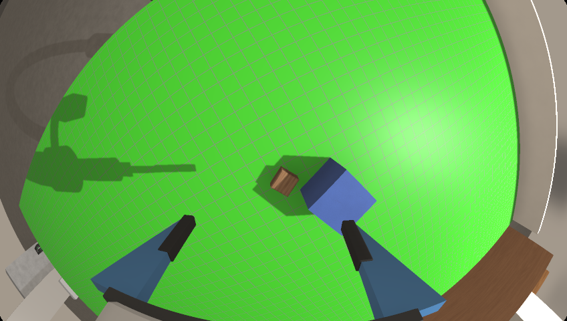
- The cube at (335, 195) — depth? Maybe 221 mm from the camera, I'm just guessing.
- 168 mm
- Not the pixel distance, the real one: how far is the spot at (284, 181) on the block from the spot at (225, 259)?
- 135 mm
